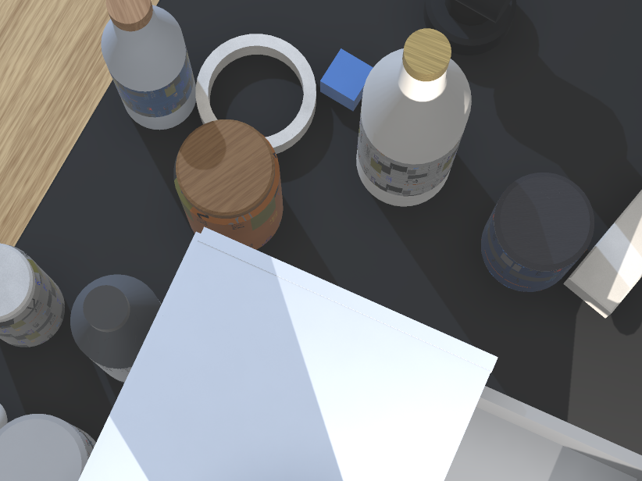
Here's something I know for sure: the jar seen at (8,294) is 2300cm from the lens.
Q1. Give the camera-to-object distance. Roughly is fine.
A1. Roughly 119cm. The 2300cm figure must have the wrong number or unit.

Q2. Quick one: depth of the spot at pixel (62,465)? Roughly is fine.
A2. Approx. 120cm.

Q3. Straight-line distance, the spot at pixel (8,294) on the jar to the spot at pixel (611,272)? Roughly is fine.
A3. Approx. 46cm.

